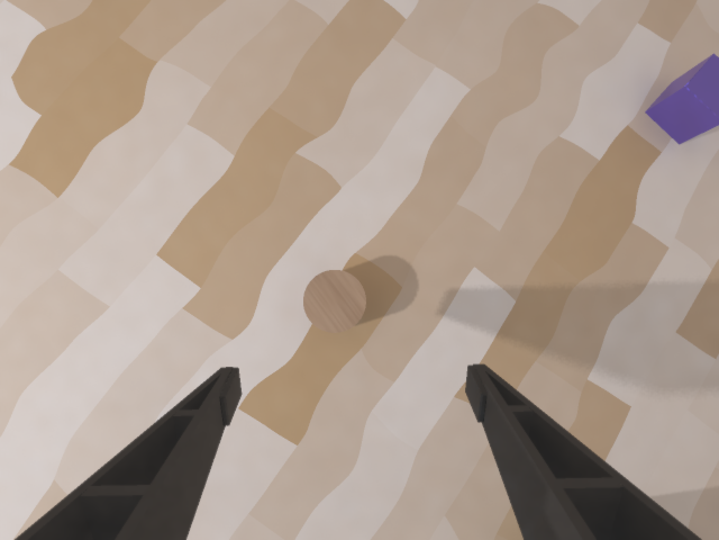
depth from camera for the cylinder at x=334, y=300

It's about 178 millimetres away.

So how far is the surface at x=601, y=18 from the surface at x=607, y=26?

6 millimetres

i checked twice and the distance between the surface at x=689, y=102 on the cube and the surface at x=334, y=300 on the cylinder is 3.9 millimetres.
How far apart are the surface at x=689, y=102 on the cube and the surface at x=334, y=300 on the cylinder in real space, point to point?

That 3.9 millimetres doesn't fit this picture. I'd estimate 205 millimetres.

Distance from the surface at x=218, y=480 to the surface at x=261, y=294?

Just about 86 millimetres.

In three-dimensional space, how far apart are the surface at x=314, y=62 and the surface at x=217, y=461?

~202 millimetres

